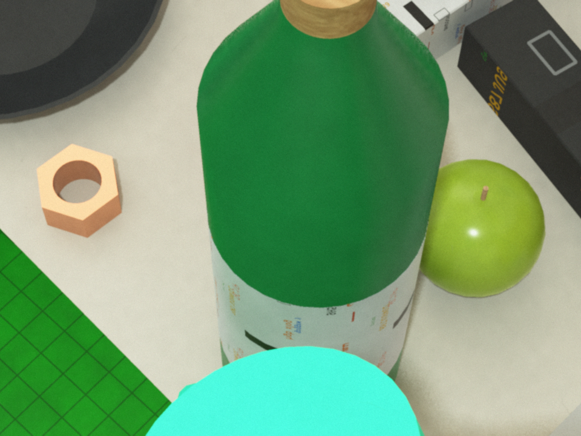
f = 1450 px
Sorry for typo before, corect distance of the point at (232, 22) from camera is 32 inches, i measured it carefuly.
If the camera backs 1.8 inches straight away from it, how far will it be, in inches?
33.8 inches.
